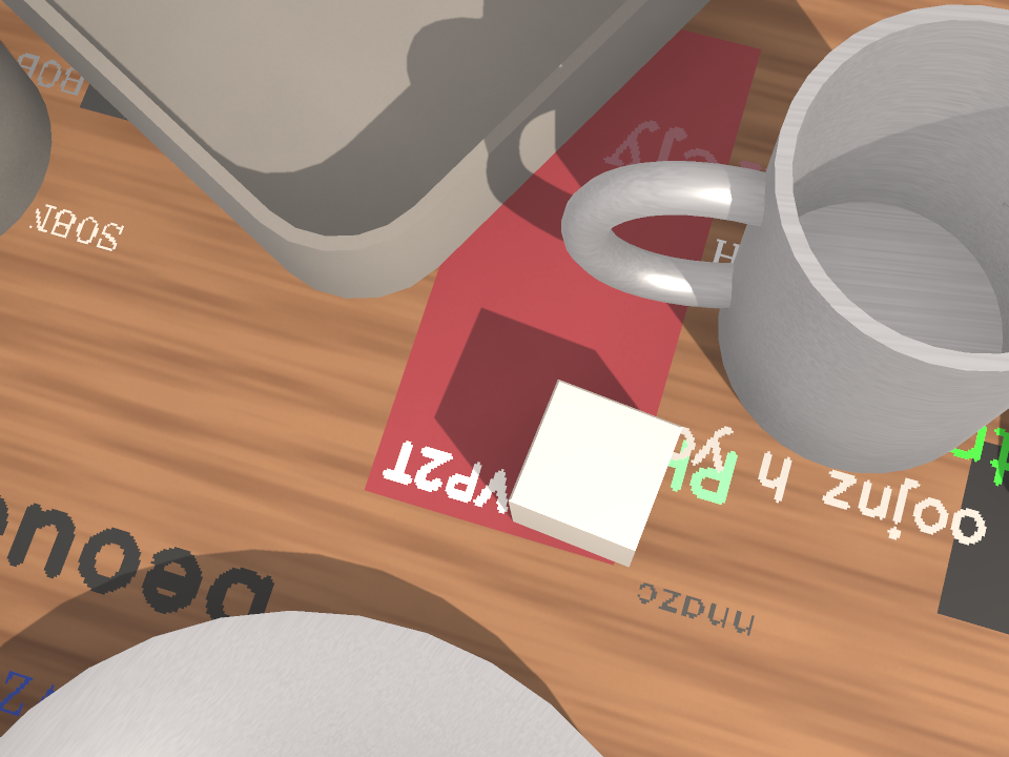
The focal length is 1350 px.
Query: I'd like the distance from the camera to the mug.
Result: 31.3 cm.
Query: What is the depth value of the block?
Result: 27.7 cm.
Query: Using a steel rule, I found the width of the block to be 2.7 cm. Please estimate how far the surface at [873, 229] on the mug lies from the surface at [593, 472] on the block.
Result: 9.2 cm.
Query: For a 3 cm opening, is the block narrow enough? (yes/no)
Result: Yes.
